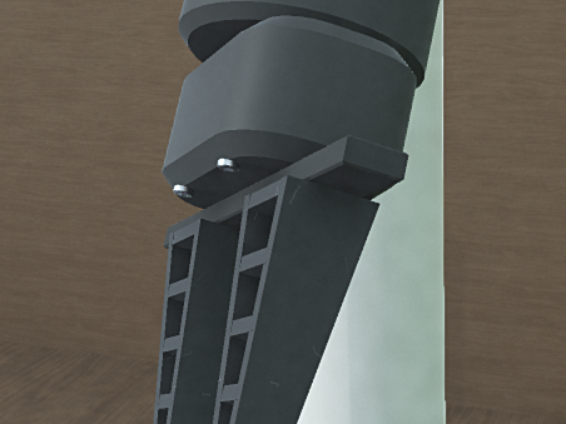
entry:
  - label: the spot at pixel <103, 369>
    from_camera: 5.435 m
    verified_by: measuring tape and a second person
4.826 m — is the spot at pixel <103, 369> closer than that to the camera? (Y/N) N
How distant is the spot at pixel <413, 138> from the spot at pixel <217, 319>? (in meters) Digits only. 0.315
